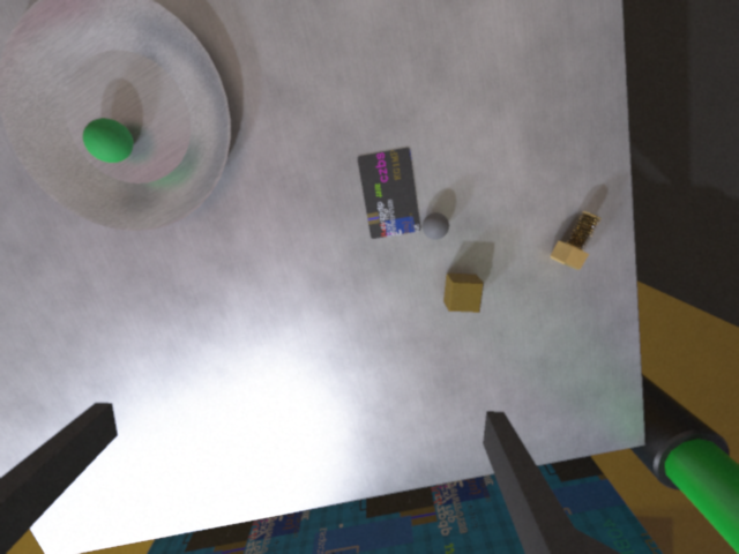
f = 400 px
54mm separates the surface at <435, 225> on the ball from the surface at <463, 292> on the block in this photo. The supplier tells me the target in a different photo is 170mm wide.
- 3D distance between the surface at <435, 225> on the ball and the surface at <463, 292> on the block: 54mm.
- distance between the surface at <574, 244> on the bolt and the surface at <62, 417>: 454mm.
